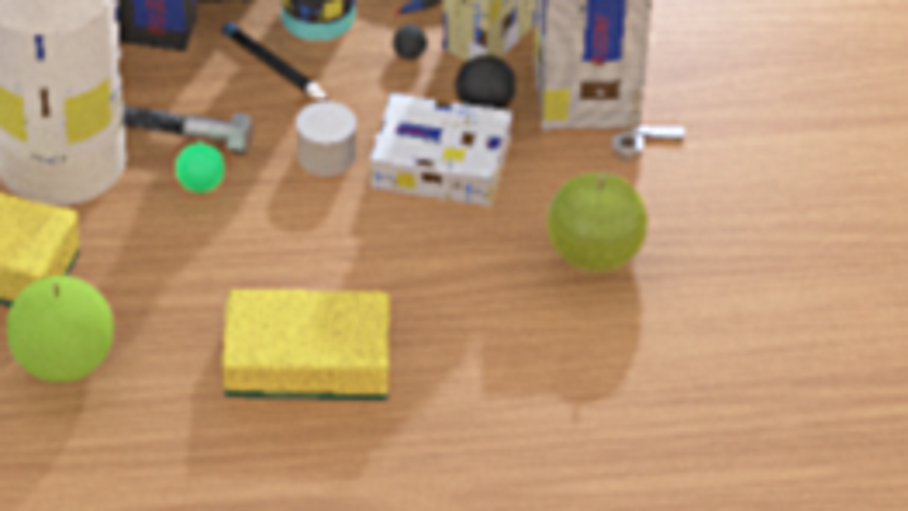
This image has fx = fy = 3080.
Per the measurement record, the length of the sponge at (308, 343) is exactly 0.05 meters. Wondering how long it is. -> 0.05 meters.
